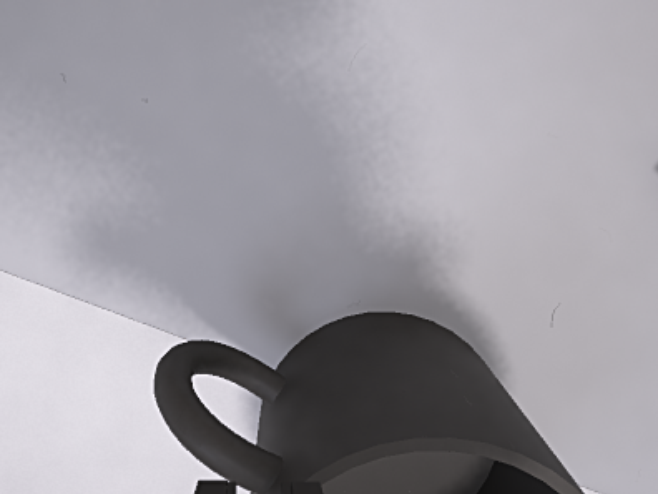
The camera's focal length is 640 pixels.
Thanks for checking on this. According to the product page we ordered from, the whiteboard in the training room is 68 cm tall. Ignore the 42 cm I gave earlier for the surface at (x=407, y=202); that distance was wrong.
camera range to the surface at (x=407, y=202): 21 cm
